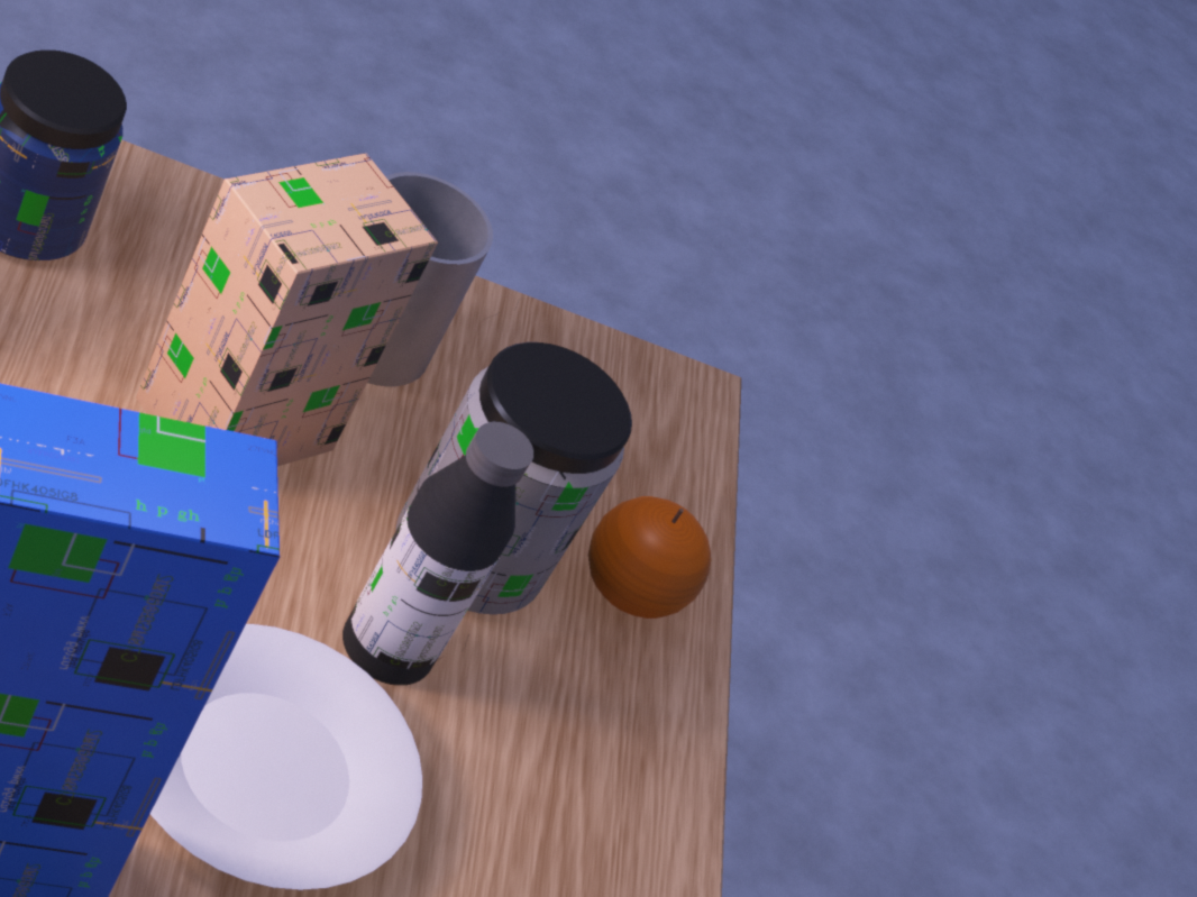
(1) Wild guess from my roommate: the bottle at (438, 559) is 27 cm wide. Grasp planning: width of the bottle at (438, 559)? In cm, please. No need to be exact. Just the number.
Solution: 5
